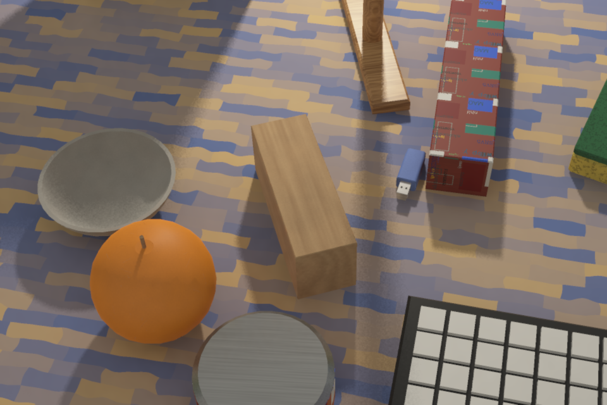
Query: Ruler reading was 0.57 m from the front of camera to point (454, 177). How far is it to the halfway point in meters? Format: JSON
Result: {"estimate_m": 0.285}
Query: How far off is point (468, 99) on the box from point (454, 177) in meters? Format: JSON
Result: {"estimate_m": 0.056}
